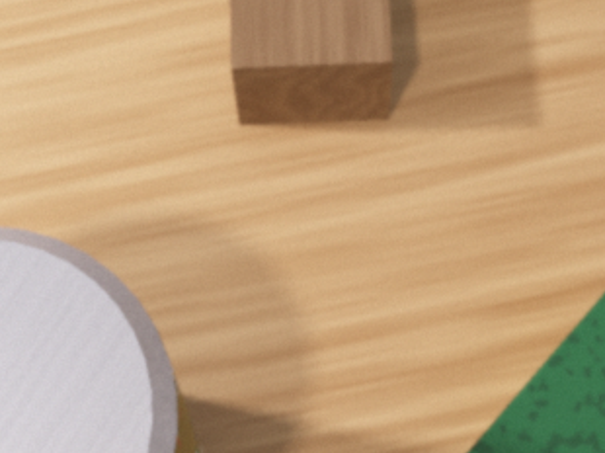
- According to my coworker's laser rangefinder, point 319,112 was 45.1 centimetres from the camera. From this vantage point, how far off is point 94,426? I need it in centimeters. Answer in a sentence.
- Relative to the camera, point 94,426 sits at a depth of 31.1 centimetres.
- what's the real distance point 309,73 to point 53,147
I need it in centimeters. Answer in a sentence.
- A string stretched from point 309,73 to point 53,147 would measure 7.7 centimetres.
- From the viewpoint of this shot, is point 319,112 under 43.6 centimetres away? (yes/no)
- no
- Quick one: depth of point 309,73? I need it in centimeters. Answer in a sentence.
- The range from the camera to point 309,73 is 42.8 centimetres.
